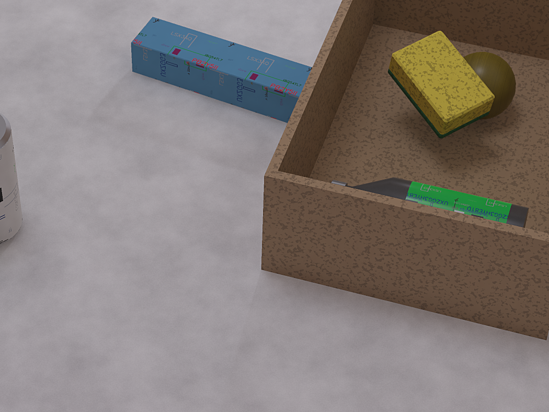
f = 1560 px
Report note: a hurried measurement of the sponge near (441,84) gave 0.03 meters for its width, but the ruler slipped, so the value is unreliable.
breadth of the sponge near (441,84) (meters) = 0.06
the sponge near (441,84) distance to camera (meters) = 1.47
